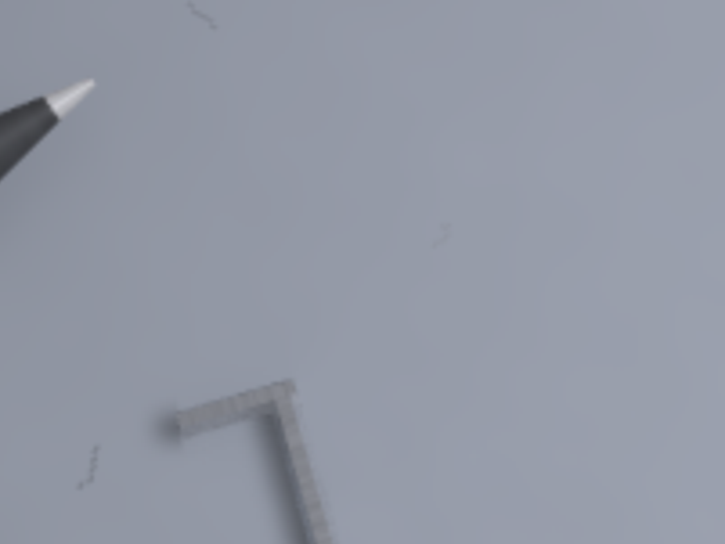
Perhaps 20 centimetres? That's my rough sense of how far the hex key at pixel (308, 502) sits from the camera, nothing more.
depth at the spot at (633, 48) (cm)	26
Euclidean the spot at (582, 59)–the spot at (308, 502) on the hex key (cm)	8
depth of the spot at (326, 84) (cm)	26
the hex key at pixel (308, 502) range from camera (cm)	23
